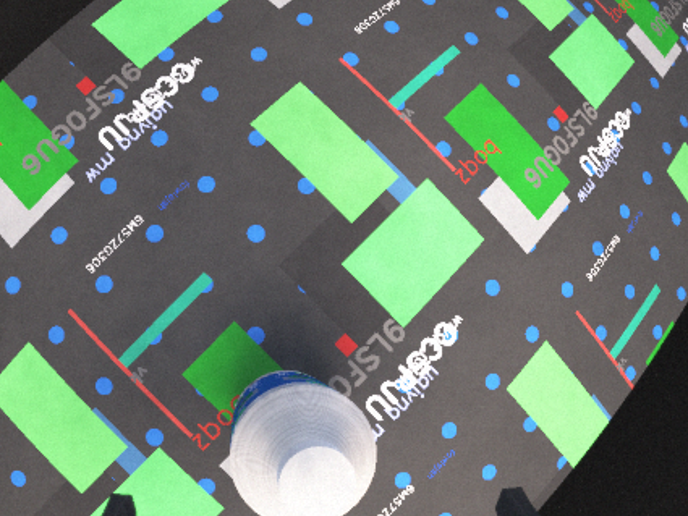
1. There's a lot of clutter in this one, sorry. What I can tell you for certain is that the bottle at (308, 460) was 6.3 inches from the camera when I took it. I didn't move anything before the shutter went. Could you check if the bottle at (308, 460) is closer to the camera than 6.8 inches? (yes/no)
Yes.
